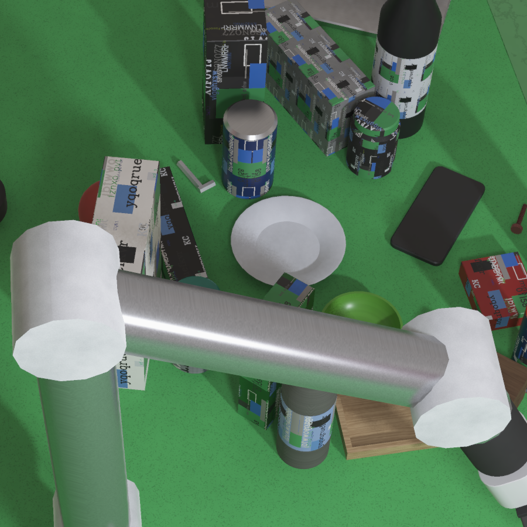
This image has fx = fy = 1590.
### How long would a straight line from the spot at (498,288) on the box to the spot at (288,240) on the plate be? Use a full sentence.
Measured in 3D, the distance from the spot at (498,288) on the box to the spot at (288,240) on the plate is 0.26 meters.

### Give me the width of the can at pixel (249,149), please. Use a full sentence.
The span of the can at pixel (249,149) from edge to edge is 0.06 meters.

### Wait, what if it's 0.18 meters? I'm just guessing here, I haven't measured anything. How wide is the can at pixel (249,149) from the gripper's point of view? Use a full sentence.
Edge to edge, the can at pixel (249,149) spans 0.06 meters.

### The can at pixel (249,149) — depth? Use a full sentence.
The distance from the camera to the can at pixel (249,149) is 1.92 meters.

